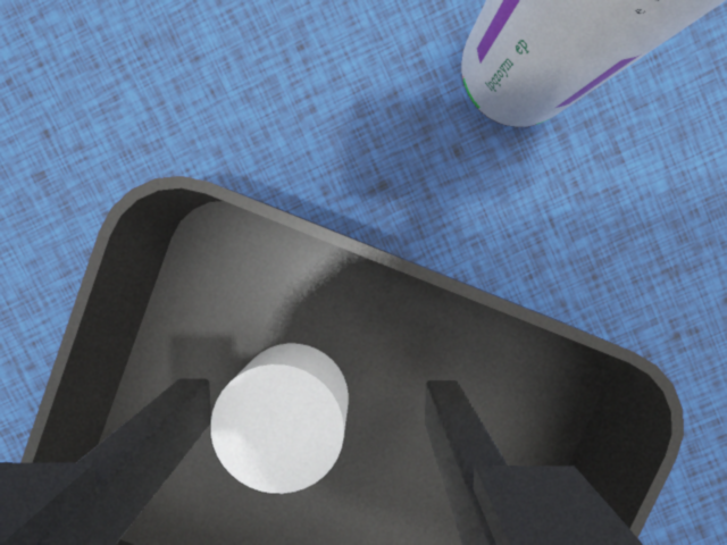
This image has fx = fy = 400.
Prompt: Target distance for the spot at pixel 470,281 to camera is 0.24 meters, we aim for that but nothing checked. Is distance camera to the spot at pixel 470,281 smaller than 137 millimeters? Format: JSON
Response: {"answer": false}

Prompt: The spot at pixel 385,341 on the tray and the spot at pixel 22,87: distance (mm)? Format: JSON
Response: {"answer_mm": 206}

